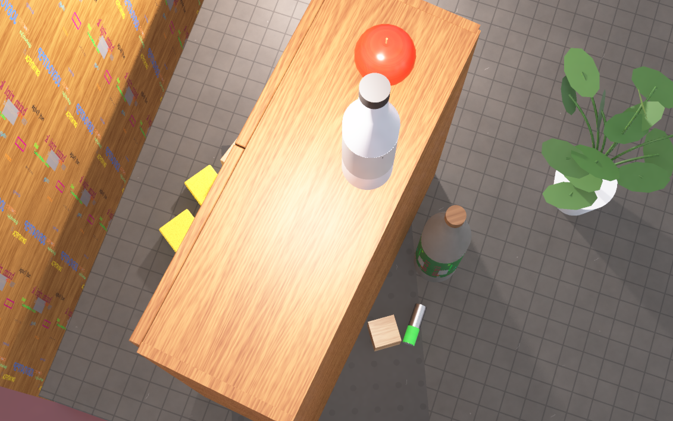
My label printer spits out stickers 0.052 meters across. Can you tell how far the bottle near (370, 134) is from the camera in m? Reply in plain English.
Around 0.97 meters.

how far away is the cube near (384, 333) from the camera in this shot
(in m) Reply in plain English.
The depth is 1.609 meters.

